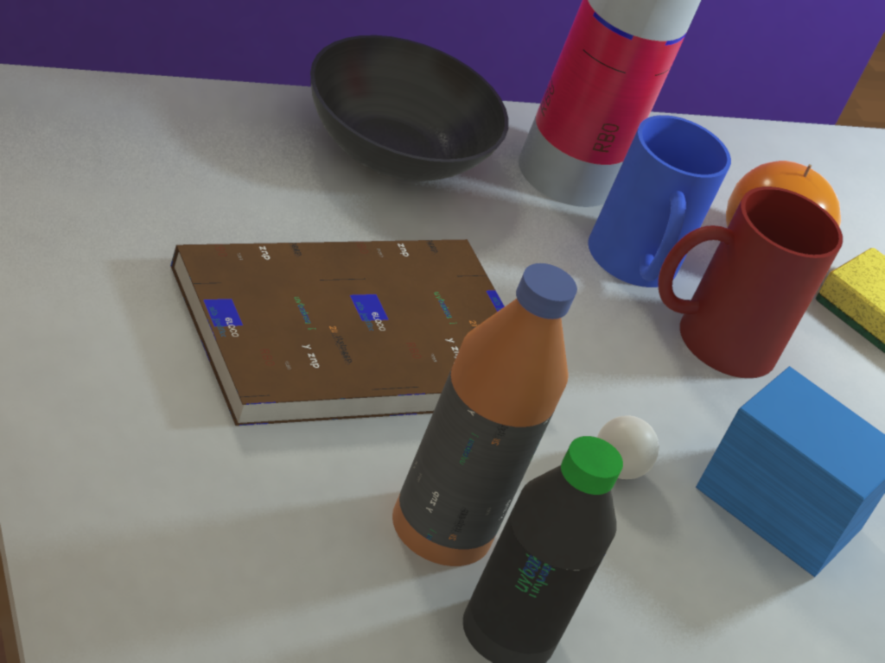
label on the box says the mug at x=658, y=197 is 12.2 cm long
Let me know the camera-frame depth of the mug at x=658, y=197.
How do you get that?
Physical span = 12.2 cm (given)
Edge pixels: (619, 279), (695, 123)
Span in pixels = √((695 - 619)² + (279 - 123)²) = 174 px
Focal length ≈ 1990 px
Depth = focal length · physical span / span in pixels = 1990 · 12.2 / 174 = 139.5 cm
